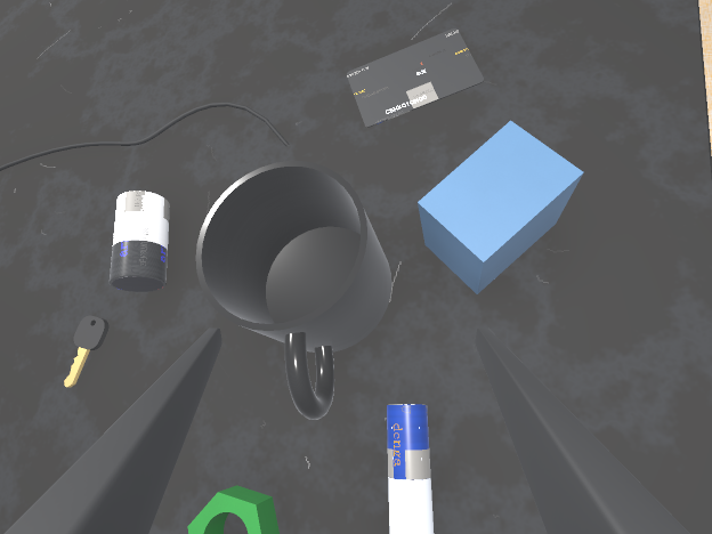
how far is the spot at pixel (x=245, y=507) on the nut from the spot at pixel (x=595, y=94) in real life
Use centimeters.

31.2 centimeters.

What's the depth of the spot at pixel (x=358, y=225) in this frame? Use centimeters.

23.9 centimeters.

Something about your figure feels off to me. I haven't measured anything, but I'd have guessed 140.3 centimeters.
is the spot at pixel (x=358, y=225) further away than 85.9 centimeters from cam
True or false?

False.

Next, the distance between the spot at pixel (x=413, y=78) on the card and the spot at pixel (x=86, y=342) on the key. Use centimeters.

29.1 centimeters.

